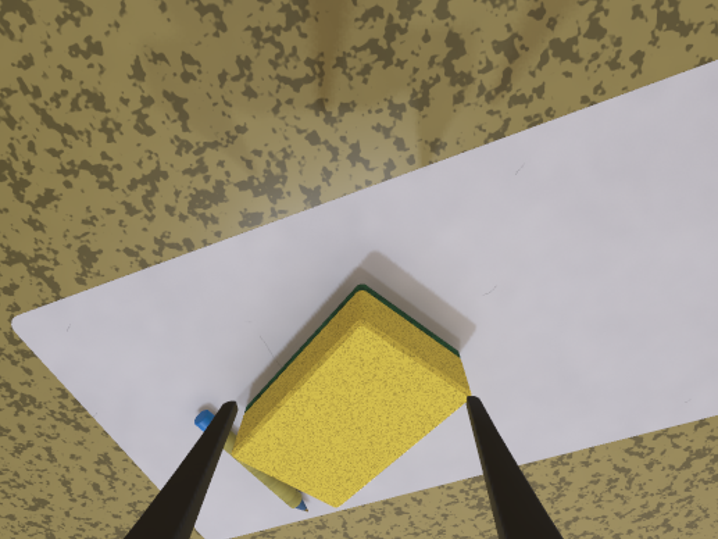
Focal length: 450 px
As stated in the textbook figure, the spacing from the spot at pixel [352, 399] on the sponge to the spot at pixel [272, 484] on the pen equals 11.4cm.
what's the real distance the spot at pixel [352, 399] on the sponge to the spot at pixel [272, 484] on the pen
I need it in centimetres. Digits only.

11.4

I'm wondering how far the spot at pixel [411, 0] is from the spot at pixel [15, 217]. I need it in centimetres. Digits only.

20.3

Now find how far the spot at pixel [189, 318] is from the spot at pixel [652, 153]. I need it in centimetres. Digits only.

24.1

